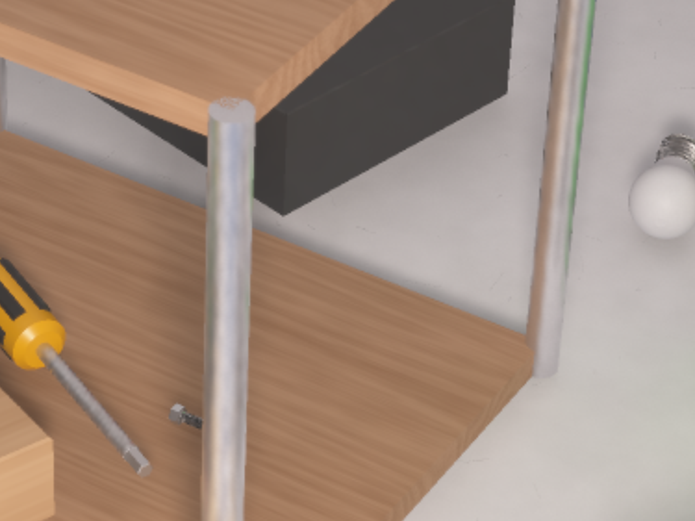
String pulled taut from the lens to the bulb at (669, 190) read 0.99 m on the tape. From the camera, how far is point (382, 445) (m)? 0.903
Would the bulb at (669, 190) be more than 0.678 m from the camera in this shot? yes
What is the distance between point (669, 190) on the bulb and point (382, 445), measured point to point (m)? 0.145
